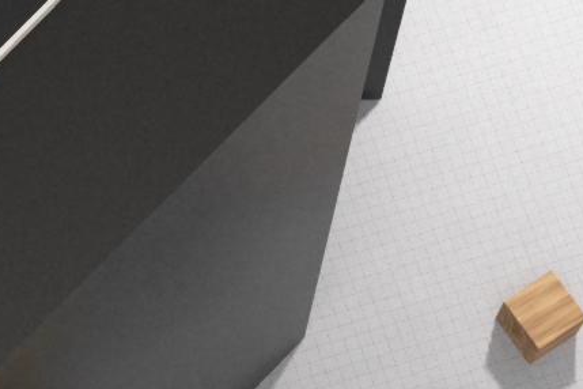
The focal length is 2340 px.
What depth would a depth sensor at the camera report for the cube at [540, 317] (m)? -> 1.54
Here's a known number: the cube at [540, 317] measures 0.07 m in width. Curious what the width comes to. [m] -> 0.07
